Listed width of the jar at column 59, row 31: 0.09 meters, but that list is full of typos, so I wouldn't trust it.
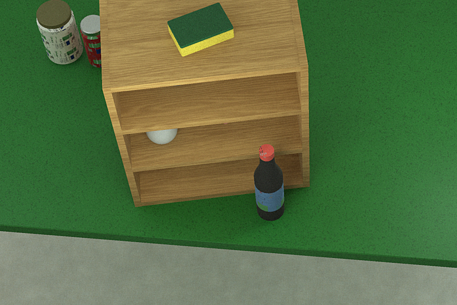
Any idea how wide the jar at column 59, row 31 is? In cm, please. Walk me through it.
Depth ~ 249.3 cm
Edge pixels: (42, 37), (76, 26)
Span in the image = sqrt((76 - 42)**2 + (37 - 26)**2) = 36 px
Focal length ~ 1080 px
Real span = depth * span in the image / focal length = 249.3 * 36 / 1080 = 8.3 cm
